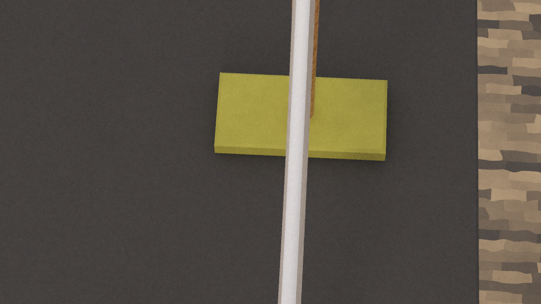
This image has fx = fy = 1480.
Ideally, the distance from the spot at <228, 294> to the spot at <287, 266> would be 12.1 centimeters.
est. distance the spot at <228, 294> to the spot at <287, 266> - 30.8 centimeters.
